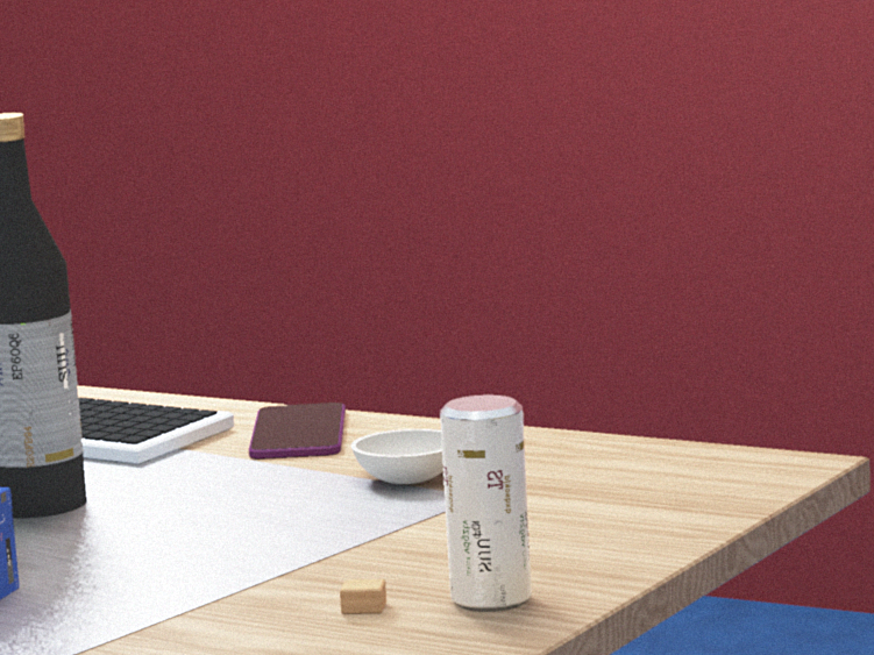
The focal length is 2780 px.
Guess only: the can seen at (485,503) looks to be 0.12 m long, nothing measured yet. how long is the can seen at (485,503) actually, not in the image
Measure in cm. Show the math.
Depth: about 179.4 cm
Opposite edges: (480, 395), (491, 611)
Apparent span = sqrt((491 - 480)^2 + (611 - 395)^2) = 216 px
Real span = depth * apparent span / focal length = 179.4 * 216 / 2780 = 13.9 cm
